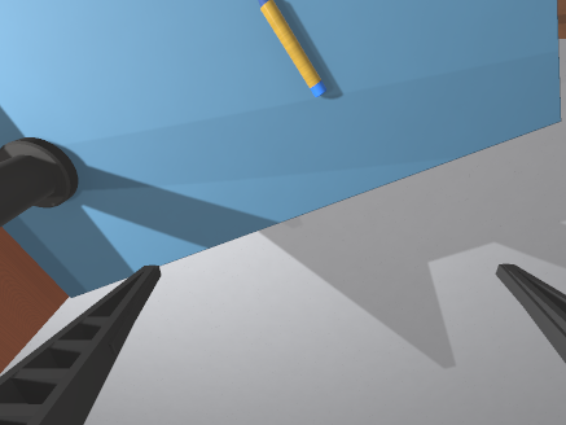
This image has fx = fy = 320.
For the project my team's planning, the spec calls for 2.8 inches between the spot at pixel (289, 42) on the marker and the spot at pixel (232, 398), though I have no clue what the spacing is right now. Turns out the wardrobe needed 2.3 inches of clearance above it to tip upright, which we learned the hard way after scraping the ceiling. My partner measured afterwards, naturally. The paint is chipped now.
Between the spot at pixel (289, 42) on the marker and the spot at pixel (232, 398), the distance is 72.8 inches.
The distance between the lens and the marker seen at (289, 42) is 13.2 inches.
